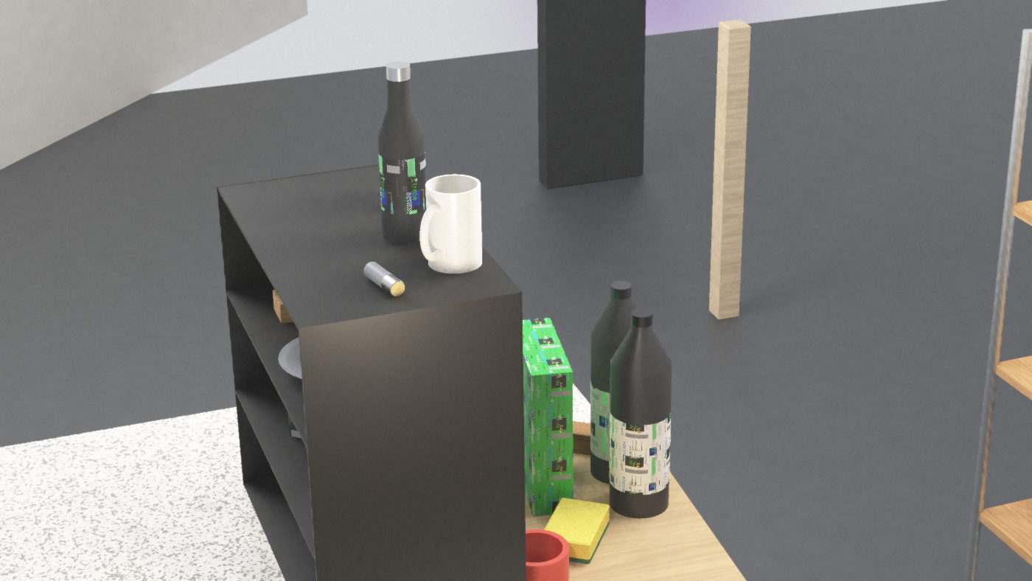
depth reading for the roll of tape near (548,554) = 2.52 m
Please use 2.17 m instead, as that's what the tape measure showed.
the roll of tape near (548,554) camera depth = 2.17 m
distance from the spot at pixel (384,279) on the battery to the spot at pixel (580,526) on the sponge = 0.48 m
